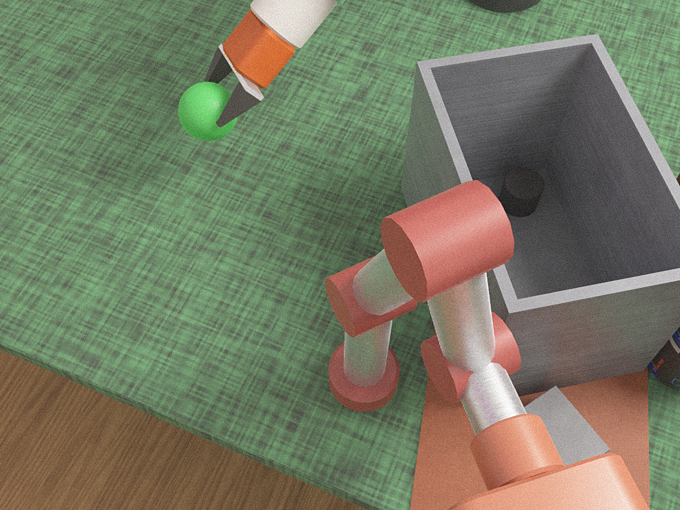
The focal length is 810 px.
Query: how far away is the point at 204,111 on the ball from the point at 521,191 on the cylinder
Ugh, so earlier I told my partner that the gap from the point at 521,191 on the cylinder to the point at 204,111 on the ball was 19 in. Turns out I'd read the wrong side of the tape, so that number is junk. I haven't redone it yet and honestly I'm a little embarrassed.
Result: approx. 15 in
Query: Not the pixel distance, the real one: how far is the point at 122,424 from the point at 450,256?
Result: approx. 45 in
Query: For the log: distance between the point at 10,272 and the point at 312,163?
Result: approx. 15 in
